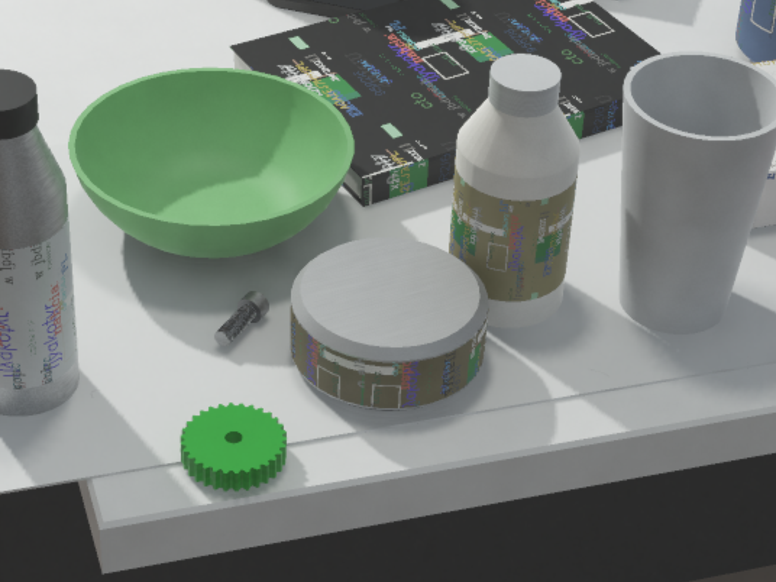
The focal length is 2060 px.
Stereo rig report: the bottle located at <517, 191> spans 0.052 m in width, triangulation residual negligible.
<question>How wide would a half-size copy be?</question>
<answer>0.026 m</answer>
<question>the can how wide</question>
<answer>0.082 m</answer>
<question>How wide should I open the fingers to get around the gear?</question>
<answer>0.042 m</answer>
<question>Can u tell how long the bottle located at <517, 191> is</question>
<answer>0.124 m</answer>
